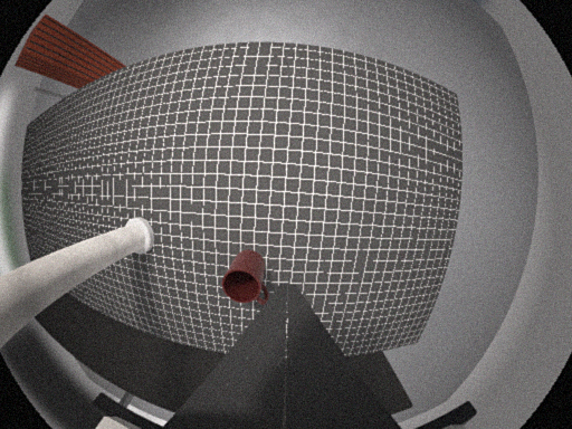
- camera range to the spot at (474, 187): 1282 millimetres
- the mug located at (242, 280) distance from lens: 395 millimetres
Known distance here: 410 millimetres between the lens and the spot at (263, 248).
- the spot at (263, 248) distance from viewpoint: 410 millimetres
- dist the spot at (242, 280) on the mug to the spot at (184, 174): 260 millimetres
